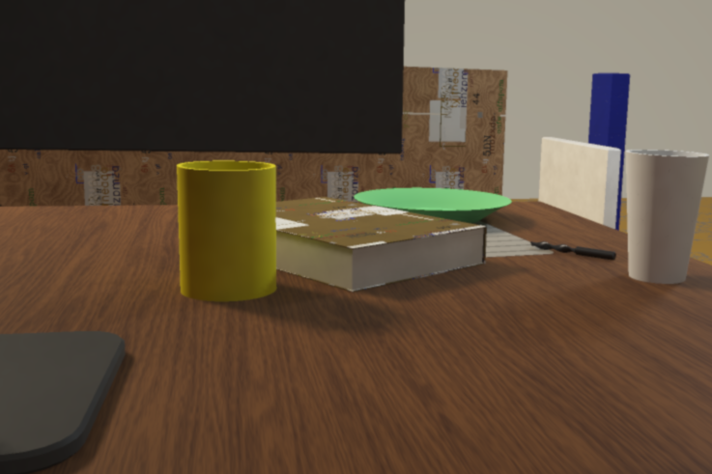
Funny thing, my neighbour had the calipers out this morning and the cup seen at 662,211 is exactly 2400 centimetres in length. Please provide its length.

That 2400 centimetres doesn't fit this picture. I'd estimate 12 centimetres.

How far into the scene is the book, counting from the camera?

About 64 centimetres.

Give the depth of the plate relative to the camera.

About 106 centimetres.

